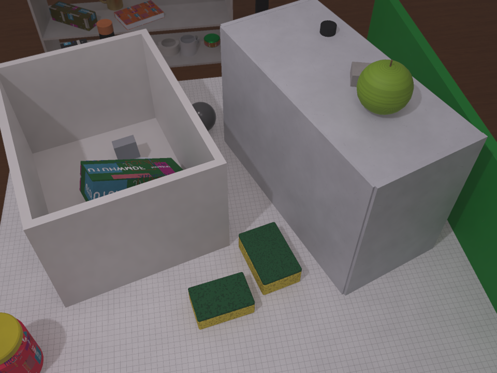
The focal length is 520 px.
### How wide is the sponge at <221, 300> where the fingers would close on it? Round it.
0.07m

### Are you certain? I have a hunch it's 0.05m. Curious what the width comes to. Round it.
0.07m

